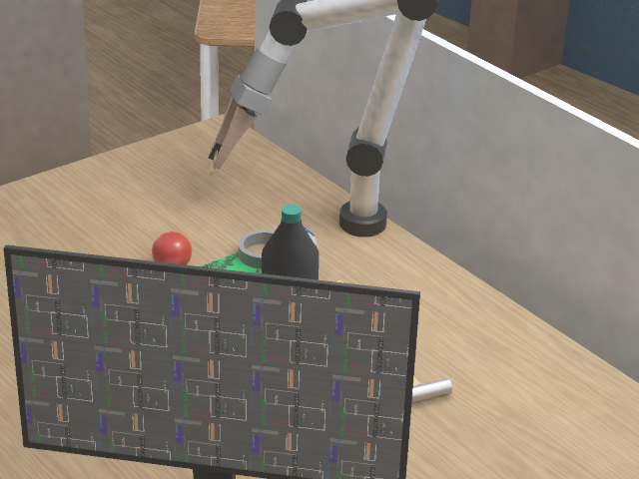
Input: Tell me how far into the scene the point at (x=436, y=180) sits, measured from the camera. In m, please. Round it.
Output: 2.8
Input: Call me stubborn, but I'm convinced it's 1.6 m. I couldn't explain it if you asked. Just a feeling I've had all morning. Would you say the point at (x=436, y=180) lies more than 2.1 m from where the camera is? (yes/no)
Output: yes
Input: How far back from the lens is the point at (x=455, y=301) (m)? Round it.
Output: 2.6
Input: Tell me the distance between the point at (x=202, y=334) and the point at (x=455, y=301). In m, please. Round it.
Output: 0.8
